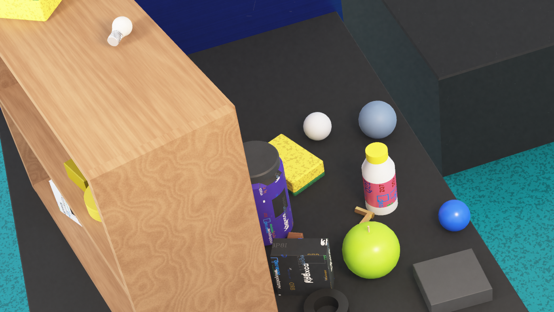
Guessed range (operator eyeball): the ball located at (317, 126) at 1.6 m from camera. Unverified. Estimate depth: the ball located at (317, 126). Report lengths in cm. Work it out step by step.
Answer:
Actual span ≈ 4.1 cm
Opposite edges: (307, 136), (327, 116)
Apparent span = √((327 − 307)² + (136 − 116)²) = 28 px
Focal length ≈ 1070 px
Distance from the camera = focal length × actual span / apparent span = 1070 × 4.1 / 28 = 156.7 cm
